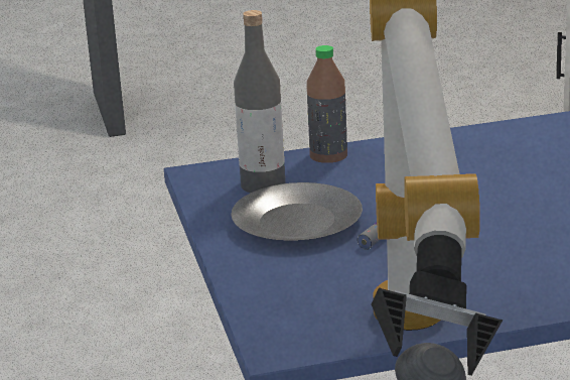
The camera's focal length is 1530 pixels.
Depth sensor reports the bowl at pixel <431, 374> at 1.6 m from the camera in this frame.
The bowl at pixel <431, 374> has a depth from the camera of 1.6 m.
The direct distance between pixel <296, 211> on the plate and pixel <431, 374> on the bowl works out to 0.9 m.
